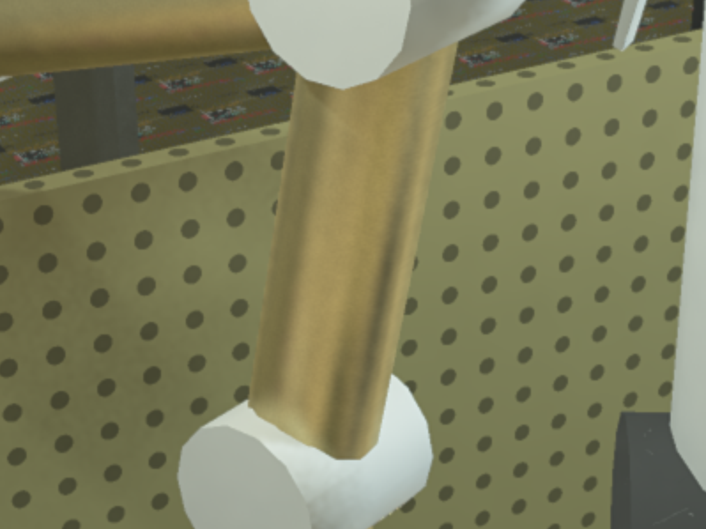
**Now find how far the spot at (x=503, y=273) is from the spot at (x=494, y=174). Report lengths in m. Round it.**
That's roughly 0.07 m.

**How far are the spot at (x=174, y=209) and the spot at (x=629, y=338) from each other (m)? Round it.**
Somewhere around 0.38 m.

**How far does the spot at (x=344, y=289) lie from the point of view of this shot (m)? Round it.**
The depth is 0.8 m.

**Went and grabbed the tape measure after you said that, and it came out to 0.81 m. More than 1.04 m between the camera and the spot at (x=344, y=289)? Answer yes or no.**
No

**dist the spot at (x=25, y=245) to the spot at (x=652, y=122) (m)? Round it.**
I get 0.45 m.

